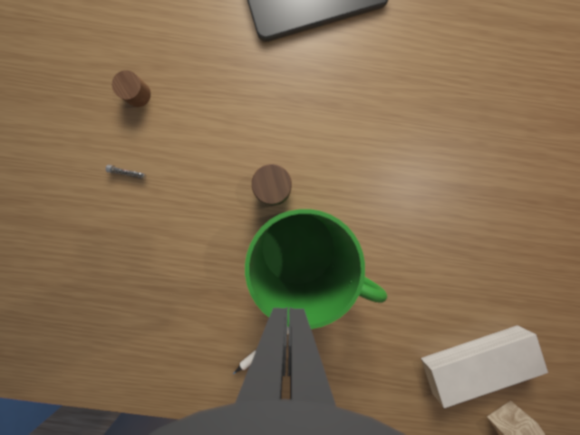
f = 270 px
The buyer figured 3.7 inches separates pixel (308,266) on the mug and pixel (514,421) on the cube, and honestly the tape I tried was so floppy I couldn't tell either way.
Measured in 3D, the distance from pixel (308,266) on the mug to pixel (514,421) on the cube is 10.5 inches.
